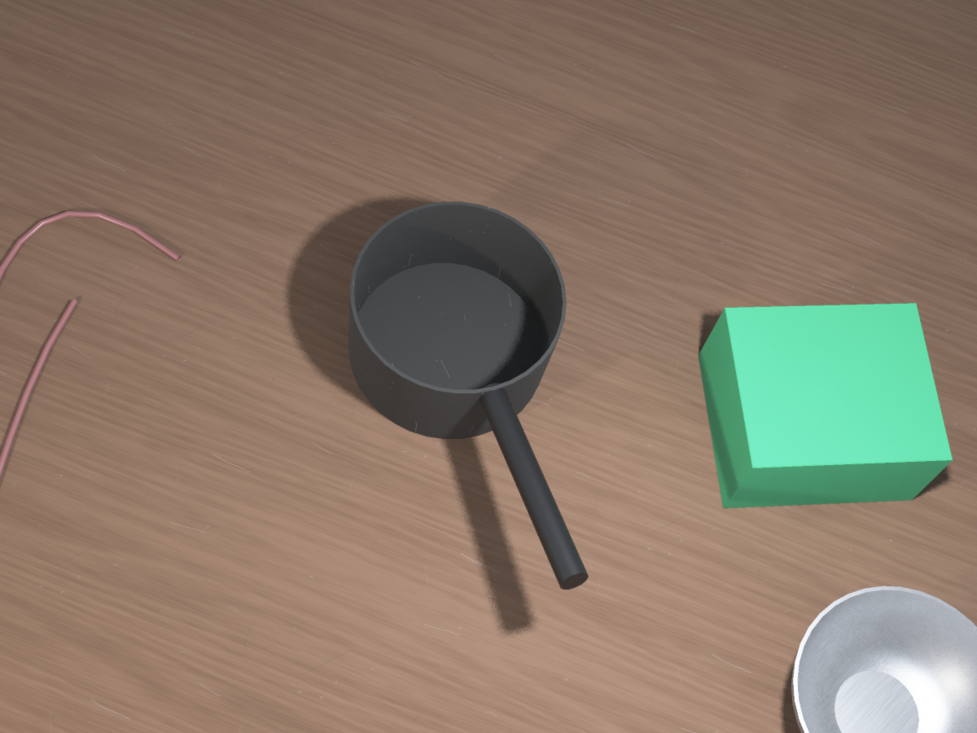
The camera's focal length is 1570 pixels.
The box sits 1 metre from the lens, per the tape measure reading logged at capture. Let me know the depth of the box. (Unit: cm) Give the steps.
Distance from the camera = 100.0 cm (from the question)
Answer: 100.0 cm
